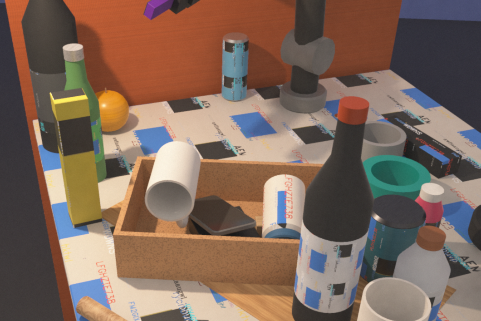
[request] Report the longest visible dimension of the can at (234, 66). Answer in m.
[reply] 0.14 meters
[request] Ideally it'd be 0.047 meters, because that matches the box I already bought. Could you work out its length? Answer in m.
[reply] 0.14 meters
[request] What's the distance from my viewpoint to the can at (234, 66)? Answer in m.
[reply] 1.254 meters
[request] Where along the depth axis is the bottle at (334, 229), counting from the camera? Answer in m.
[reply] 0.672 meters
